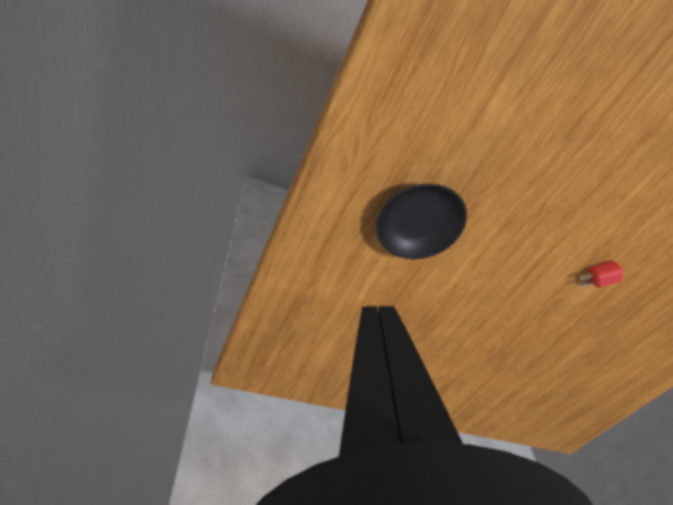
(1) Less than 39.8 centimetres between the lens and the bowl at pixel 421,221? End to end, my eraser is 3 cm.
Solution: no
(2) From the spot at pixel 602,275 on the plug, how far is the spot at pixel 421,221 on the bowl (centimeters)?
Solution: 24.9 centimetres
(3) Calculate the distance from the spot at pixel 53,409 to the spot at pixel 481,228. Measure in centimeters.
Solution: 243.9 centimetres
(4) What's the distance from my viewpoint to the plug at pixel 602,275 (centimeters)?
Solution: 52.5 centimetres
